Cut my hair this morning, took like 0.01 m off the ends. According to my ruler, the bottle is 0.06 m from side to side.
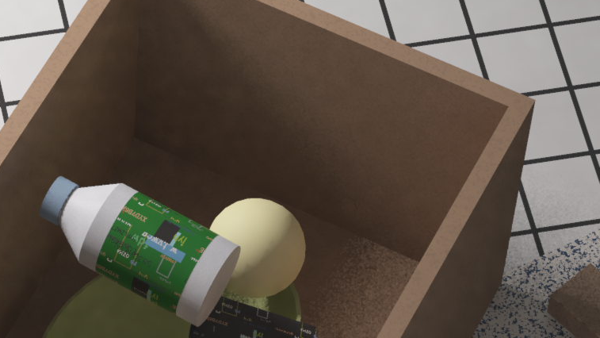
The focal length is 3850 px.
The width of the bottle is 0.06 m.
